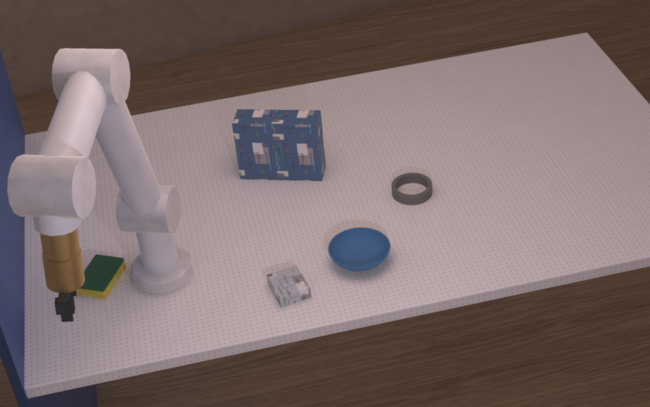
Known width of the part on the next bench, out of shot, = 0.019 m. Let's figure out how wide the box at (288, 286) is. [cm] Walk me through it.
Distance ≈ 228.8 cm
Opposite edges: (272, 291), (305, 280)
Size in pixels = √((305 − 272)² + (291 − 280)²) = 35 px
Focal length ≈ 1090 px
Actual size = distance × size in pixels / focal length = 228.8 × 35 / 1090 = 7.3 cm
